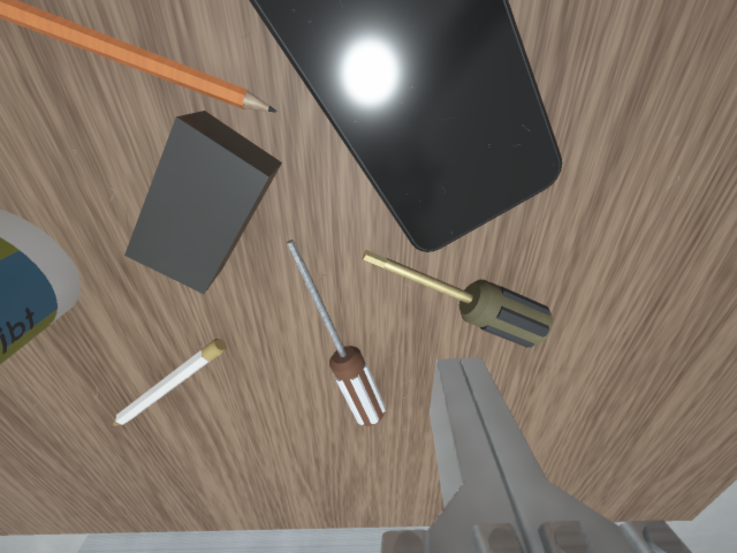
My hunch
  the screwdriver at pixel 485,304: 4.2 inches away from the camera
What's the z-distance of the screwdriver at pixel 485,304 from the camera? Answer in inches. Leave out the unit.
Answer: 5.8
